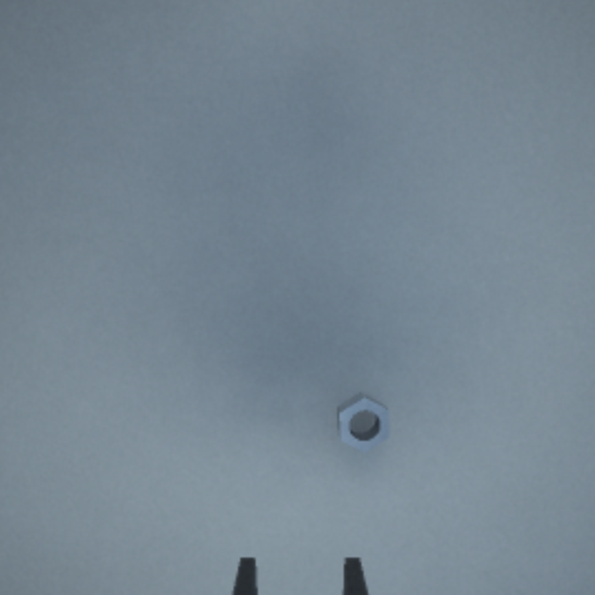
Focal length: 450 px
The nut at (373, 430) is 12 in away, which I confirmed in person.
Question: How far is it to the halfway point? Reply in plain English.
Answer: Going by the figure you gave, it's 6 in.

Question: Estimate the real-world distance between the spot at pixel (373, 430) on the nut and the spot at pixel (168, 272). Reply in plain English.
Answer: Straight line: 7.2 in.

